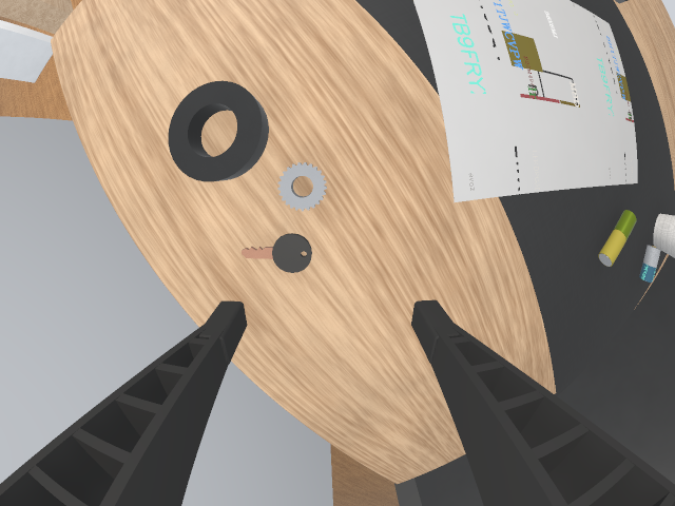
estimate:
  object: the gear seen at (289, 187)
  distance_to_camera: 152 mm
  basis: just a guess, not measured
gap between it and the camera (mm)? approx. 149 mm
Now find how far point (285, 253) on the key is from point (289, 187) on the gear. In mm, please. approx. 43 mm
